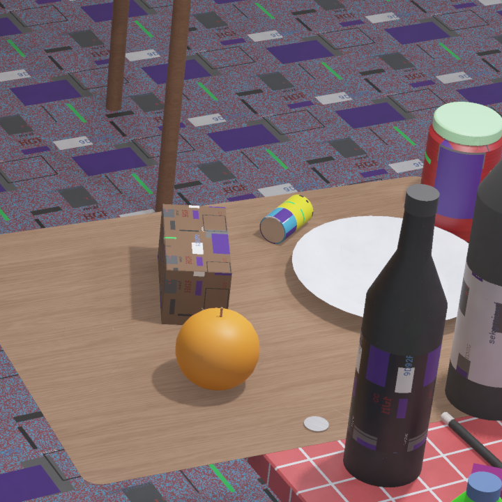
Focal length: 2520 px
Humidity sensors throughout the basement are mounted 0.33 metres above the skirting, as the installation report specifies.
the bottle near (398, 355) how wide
0.07 metres

